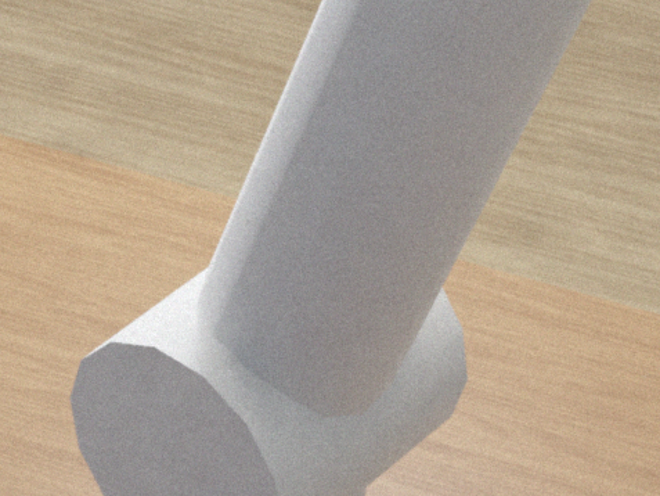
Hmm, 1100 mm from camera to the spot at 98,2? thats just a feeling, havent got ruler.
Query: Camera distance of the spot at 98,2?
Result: 3110 mm
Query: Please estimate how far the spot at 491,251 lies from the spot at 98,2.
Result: 519 mm
